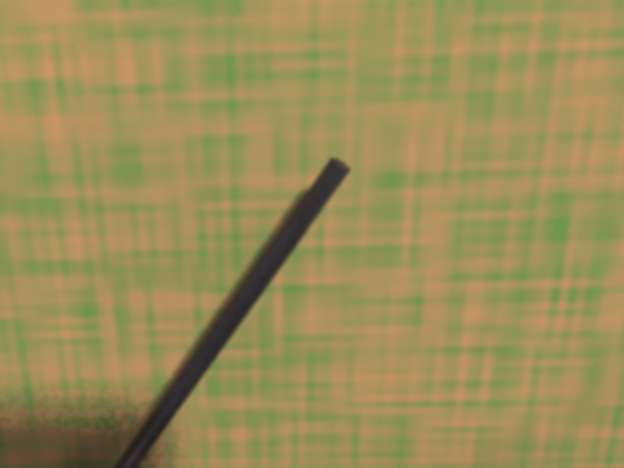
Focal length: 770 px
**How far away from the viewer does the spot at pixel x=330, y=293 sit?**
12.4 centimeters

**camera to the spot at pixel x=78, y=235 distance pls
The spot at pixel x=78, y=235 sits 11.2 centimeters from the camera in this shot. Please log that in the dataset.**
11.2 centimeters

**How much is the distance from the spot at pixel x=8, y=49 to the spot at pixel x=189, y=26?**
2.5 centimeters

